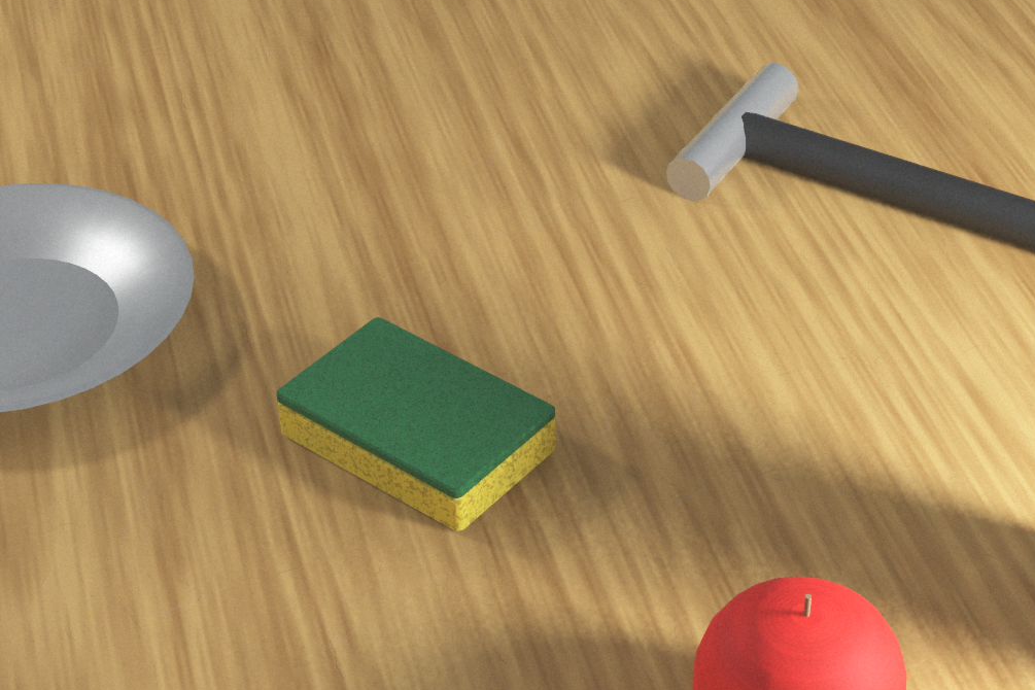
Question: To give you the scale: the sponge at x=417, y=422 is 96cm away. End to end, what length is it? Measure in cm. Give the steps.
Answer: Depth ≈ 96.0 cm (as stated)
Edges: (315, 362), (521, 478)
Size in pixels = √((521 − 315)² + (478 − 362)²) = 236 px
Focal length ≈ 2050 px
Real size = depth × size in pixels / focal length = 96.0 × 236 / 2050 = 11.1 cm
